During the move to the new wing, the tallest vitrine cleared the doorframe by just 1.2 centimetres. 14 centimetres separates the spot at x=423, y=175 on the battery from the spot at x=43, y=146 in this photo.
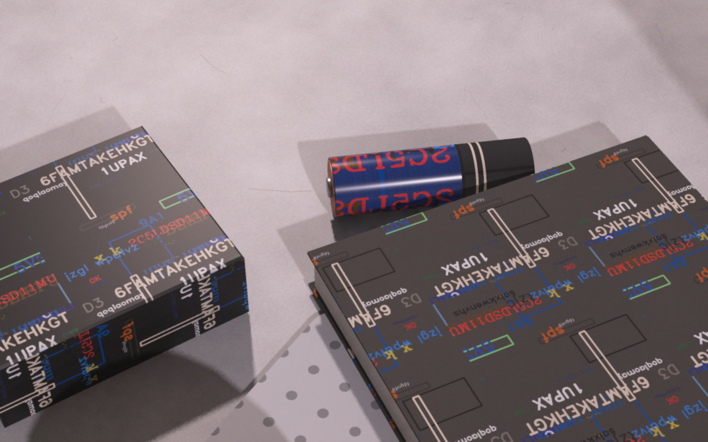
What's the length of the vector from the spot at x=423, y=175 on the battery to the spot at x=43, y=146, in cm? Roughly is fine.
A straight line from the spot at x=423, y=175 on the battery to the spot at x=43, y=146 would be 14 centimetres long.
